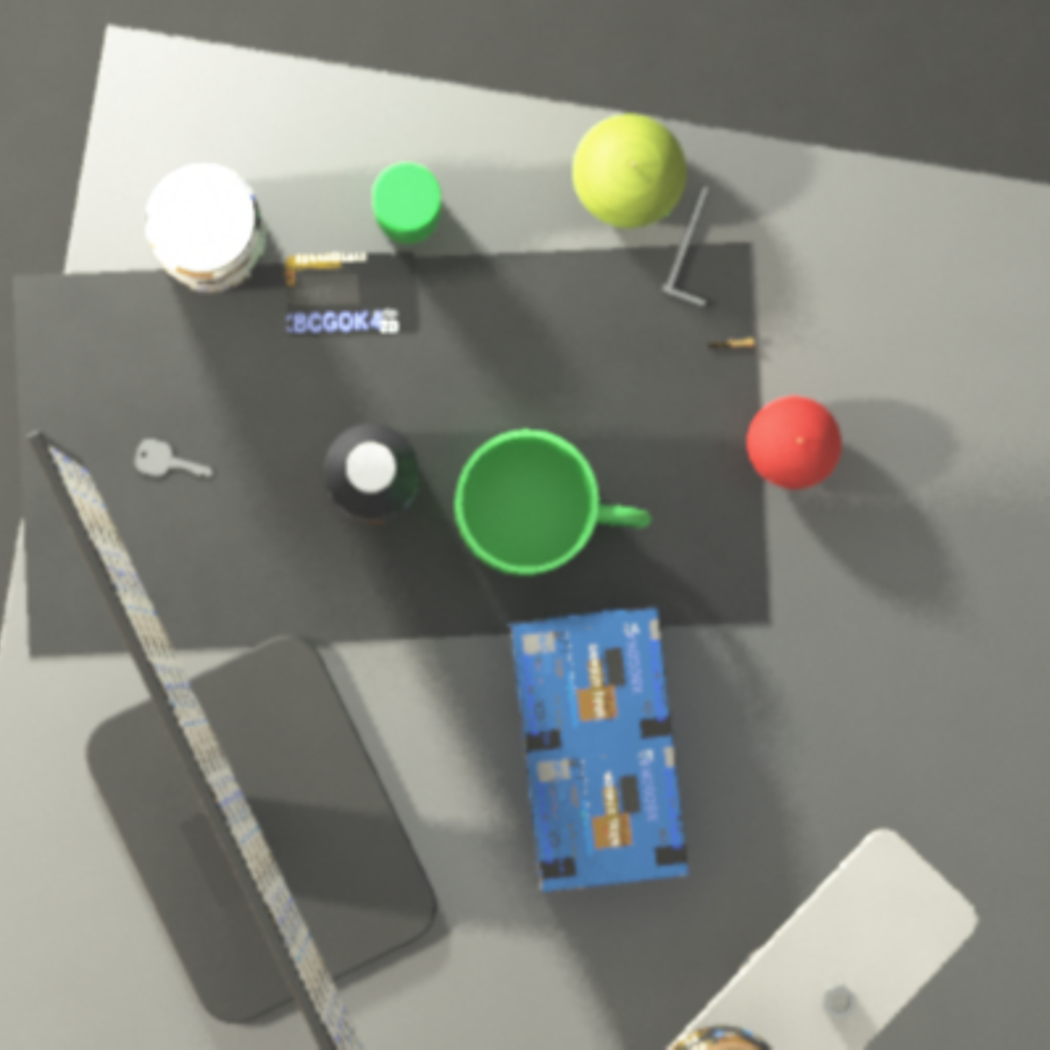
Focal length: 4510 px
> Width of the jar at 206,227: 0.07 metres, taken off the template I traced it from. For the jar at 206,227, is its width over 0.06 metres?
Yes.
